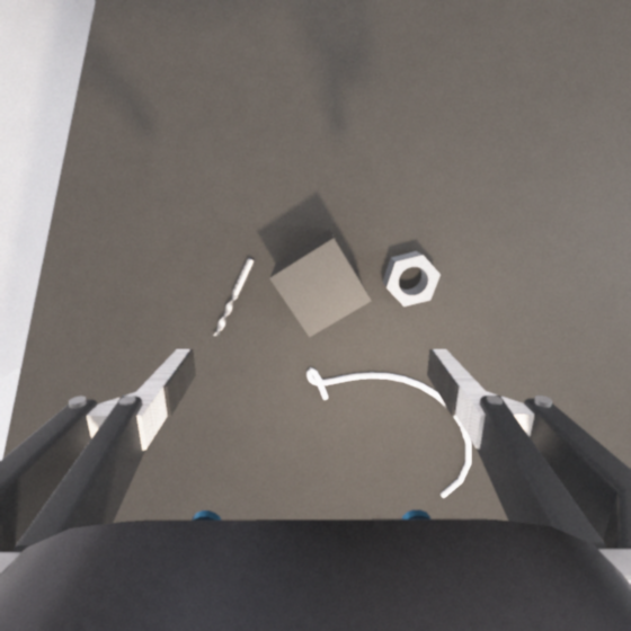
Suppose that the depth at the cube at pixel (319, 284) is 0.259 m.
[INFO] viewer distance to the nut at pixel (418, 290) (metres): 0.302
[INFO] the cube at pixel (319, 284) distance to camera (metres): 0.259
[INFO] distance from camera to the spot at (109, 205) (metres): 0.288
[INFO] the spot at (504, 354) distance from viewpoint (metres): 0.332
